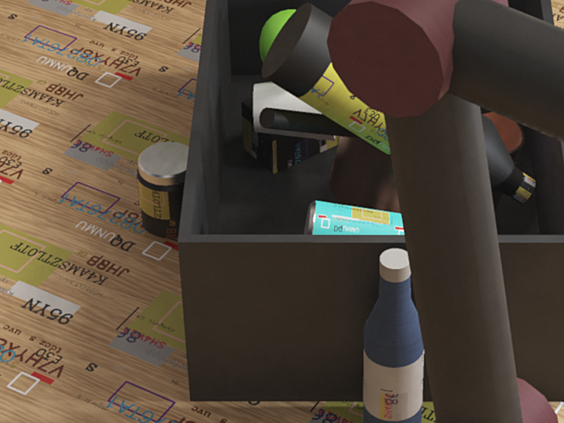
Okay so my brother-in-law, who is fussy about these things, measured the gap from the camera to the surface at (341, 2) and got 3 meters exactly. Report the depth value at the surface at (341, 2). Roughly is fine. Depth: 3 meters.
